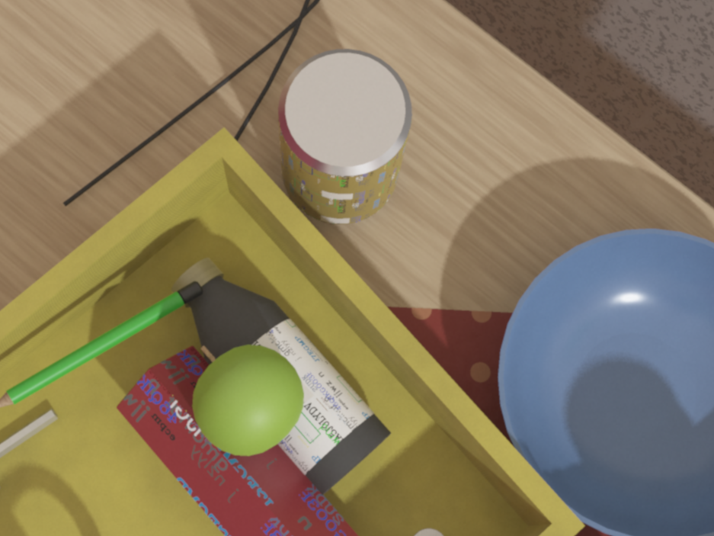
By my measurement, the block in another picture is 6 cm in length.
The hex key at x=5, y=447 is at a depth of 71.9 cm.
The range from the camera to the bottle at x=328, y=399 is 68.9 cm.
